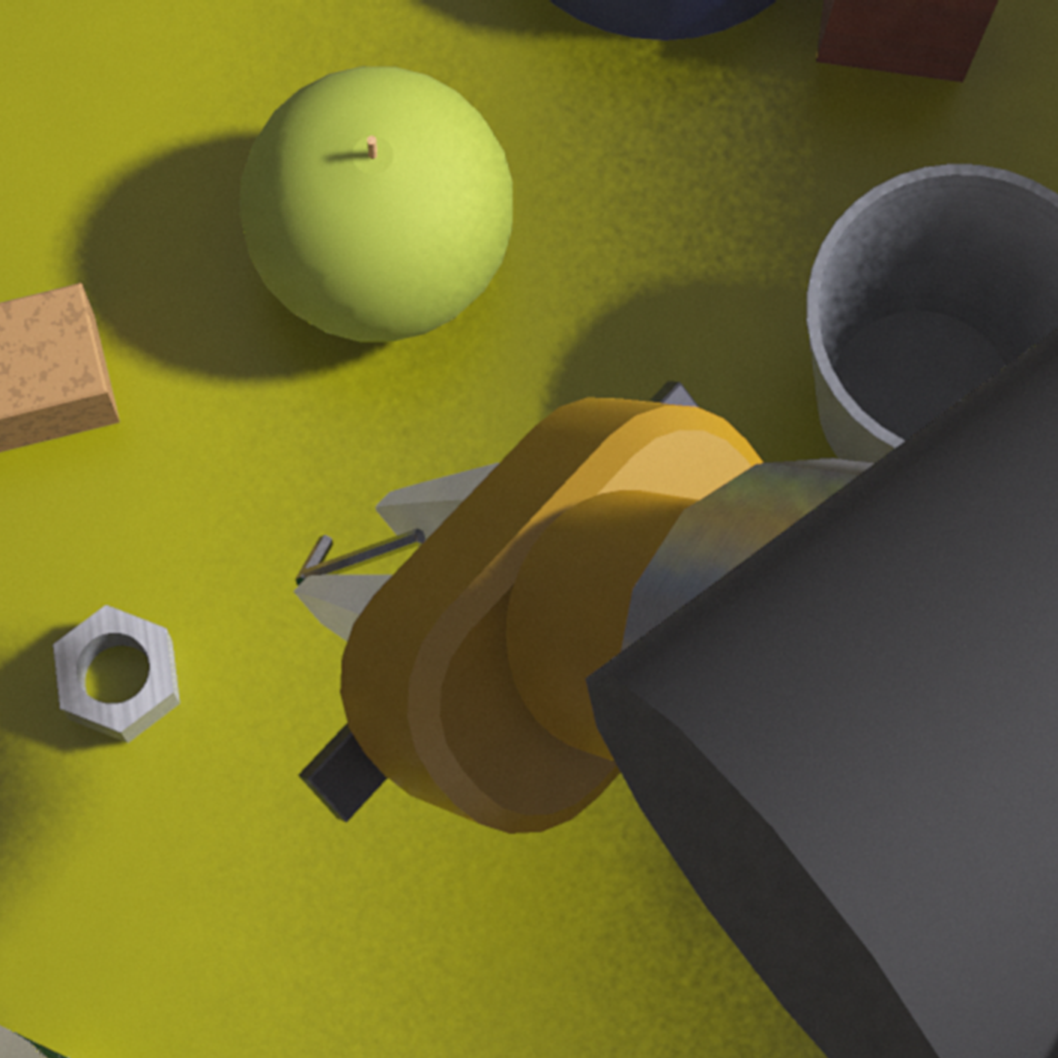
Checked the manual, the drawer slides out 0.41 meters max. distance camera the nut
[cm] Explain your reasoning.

Real size ≈ 3.6 cm
Opposite edges: (65, 712), (167, 635)
Size in pixels = √((167 - 65)² + (712 - 635)²) = 128 px
Focal length ≈ 2640 px
Depth = focal length · real size / size in pixels = 2640 · 3.6 / 128 = 74.2 cm
